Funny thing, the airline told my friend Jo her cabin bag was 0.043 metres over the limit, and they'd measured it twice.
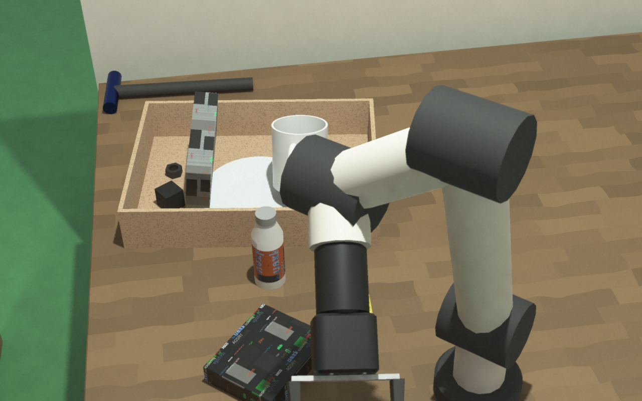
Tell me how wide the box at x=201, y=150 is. Roughly 0.04 metres.
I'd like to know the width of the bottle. Roughly 0.04 metres.
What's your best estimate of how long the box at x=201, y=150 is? Roughly 0.2 metres.
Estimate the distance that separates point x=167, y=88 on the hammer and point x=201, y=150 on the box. Roughly 0.36 metres.
